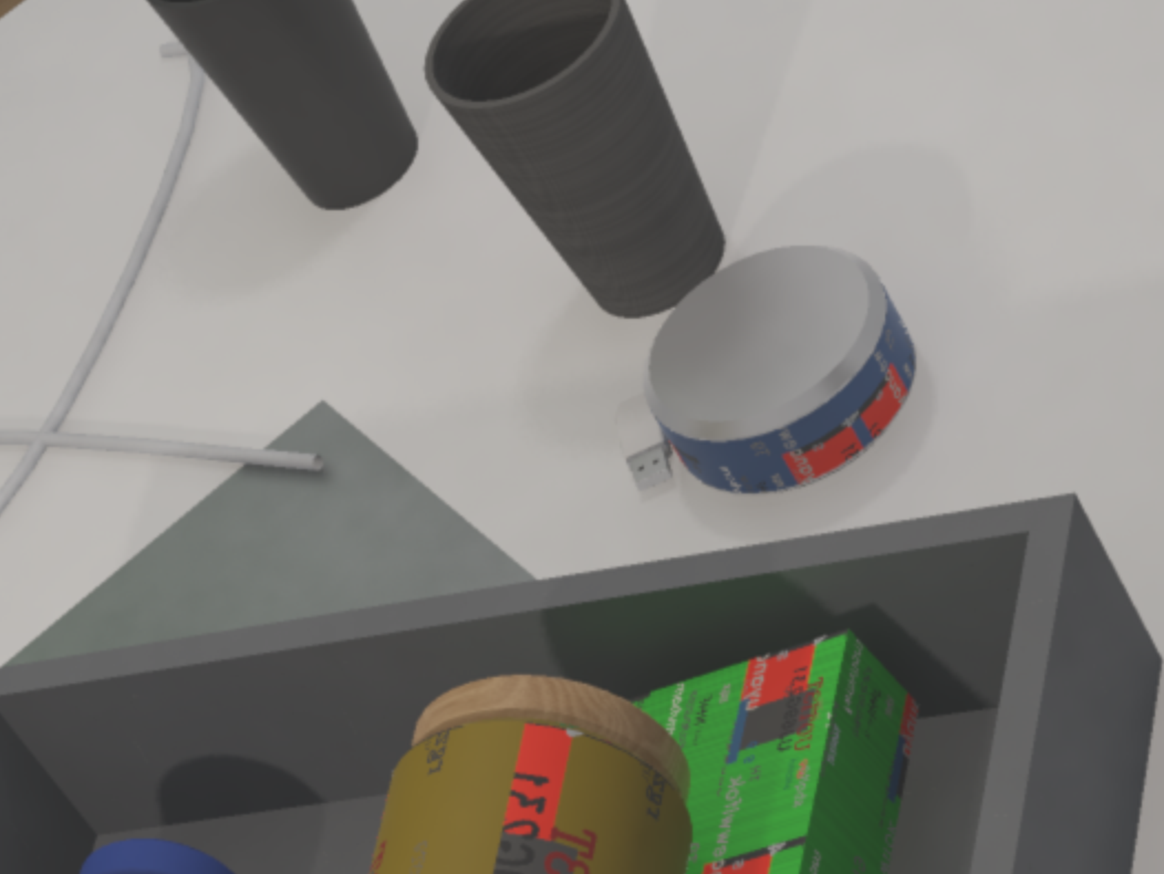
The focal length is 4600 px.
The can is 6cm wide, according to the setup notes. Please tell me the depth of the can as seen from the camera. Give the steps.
Physical size ≈ 6.0 cm, as given
Endpoints: (667, 437), (891, 303)
Size in the image = √((891 − 667)² + (437 − 303)²) = 261 px
Distance from the camera = focal length × physical size ÷ size in the image = 4600 × 6.0 ÷ 261 = 105.7 cm
